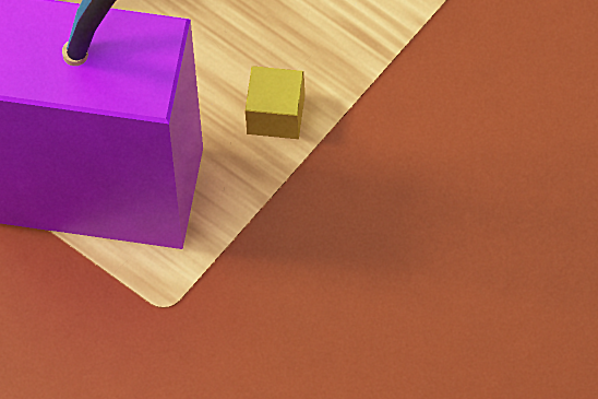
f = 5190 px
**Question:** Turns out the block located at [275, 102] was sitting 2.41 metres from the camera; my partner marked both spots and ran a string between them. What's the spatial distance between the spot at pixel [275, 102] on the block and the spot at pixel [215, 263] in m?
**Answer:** 0.08 metres

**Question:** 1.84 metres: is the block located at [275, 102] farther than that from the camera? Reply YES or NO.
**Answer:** YES

